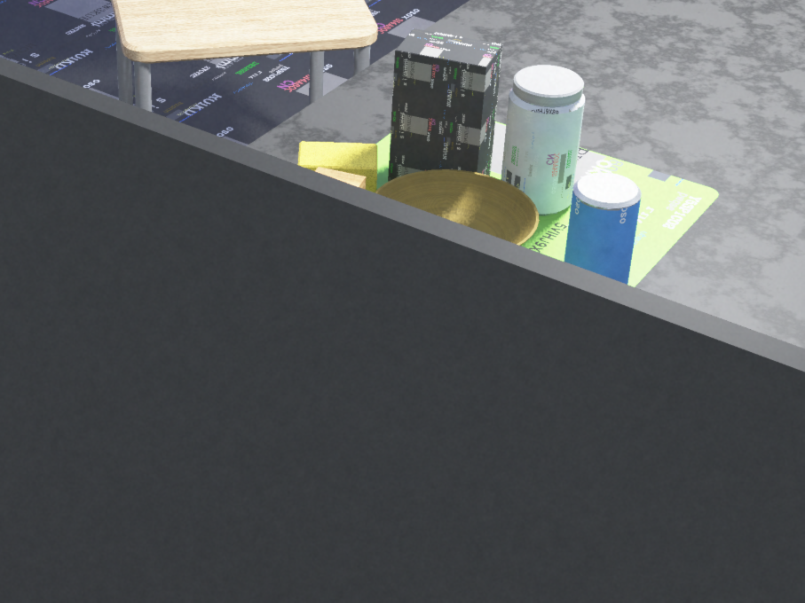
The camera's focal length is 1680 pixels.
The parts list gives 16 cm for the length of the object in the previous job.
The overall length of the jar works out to 15 cm.
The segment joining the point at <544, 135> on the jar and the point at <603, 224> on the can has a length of 18 cm.
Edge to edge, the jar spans 8 cm.
